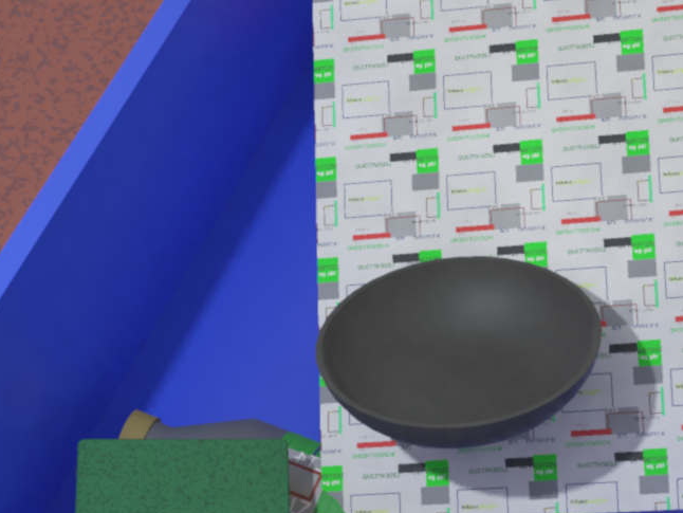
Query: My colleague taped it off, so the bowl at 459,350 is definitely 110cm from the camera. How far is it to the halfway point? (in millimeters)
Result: 550 mm
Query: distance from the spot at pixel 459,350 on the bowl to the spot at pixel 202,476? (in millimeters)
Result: ~142 mm
